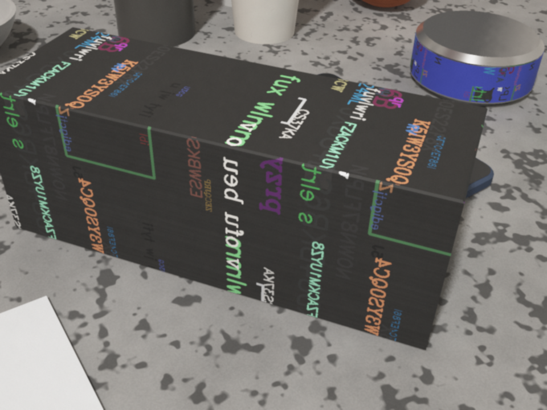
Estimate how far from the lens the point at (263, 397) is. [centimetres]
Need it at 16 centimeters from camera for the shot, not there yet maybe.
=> 25 centimeters
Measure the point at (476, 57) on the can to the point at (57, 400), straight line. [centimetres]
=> 31 centimeters
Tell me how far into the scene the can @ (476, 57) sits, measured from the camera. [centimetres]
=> 41 centimeters
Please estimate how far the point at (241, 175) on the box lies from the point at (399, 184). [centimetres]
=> 6 centimeters
